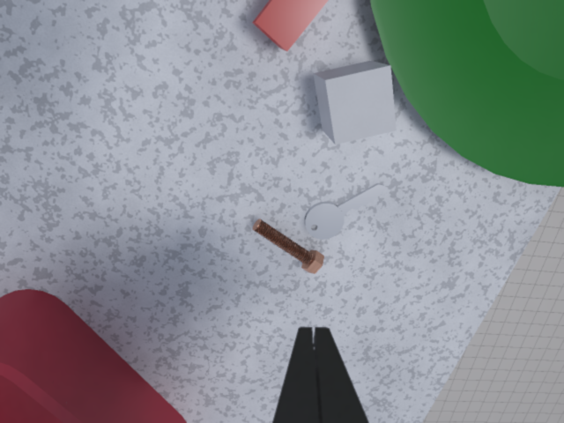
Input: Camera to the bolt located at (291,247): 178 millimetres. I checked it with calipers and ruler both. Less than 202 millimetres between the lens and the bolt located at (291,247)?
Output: yes
